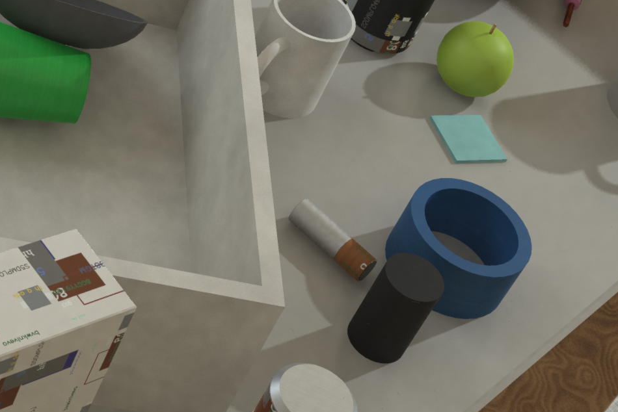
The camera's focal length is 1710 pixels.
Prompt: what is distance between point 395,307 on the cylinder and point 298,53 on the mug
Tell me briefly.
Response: 24.1 cm

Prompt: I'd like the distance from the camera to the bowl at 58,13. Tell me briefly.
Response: 117.2 cm from the camera.

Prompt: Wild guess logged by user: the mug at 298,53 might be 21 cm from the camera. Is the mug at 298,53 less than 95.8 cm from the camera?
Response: no

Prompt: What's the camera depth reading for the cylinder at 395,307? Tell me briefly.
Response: 115.6 cm from the camera.

